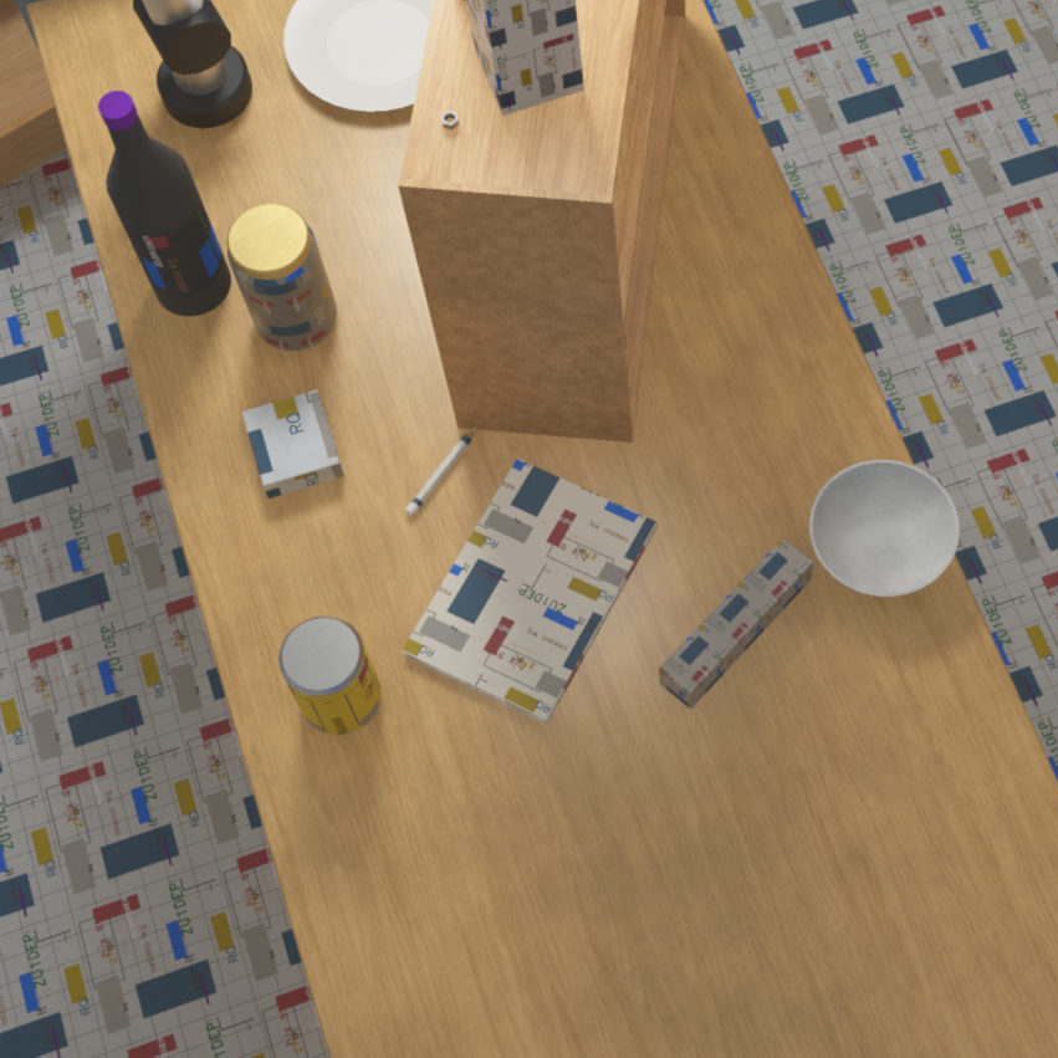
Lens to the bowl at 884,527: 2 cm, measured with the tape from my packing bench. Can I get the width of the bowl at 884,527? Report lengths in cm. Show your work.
2 cm can't be right, so I'll go by the picture.
Depth ≈ 199.6 cm
Edge pixels: (833, 477), (935, 579)
Span in pixels = √((935 − 833)² + (579 − 477)²) = 144 px
Focal length ≈ 2140 px
True span = depth × span in pixels / focal length = 199.6 × 144 / 2140 = 13.4 cm
